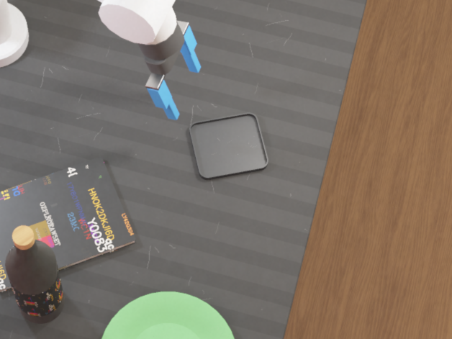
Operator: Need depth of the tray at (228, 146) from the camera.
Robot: roughly 2.06 m
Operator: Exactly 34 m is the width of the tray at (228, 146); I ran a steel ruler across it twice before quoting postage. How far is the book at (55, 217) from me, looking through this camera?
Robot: roughly 2 m
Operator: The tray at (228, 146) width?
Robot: 34 m can't be right. It looks like about 0.12 m.
